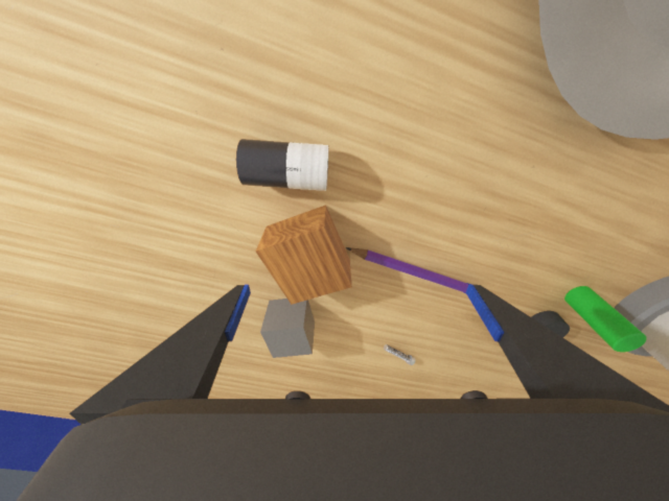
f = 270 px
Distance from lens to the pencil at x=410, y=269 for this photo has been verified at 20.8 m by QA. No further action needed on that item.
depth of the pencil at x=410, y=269 Roughly 20.8 centimeters. The 20.8 m figure must have the wrong number or unit.
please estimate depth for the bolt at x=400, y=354 27.3 centimeters
